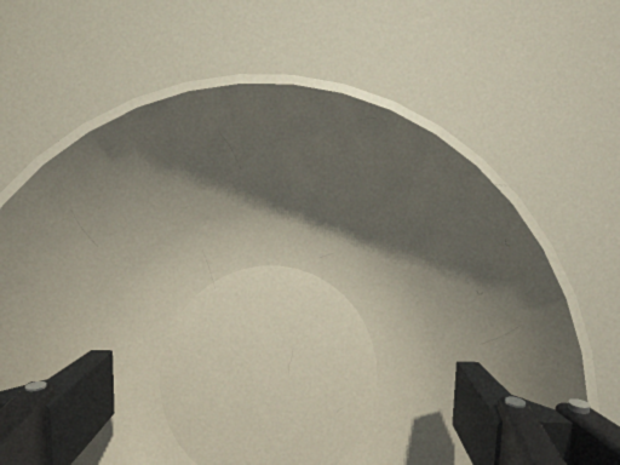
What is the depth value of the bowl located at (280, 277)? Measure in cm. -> 18.2 cm or so.
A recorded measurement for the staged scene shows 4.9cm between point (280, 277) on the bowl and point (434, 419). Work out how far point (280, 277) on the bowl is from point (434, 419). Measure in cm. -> 4.9 cm, as you mentioned.
